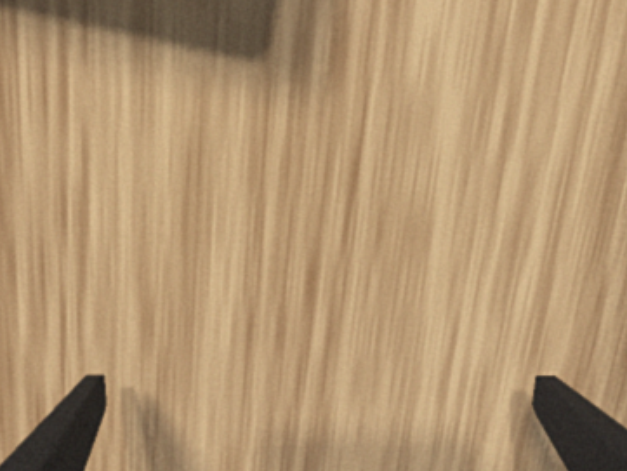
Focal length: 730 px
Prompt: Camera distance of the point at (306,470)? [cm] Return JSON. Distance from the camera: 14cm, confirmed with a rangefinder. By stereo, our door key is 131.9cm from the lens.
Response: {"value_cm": 14}

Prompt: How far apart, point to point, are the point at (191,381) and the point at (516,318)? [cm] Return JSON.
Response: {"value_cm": 6.1}

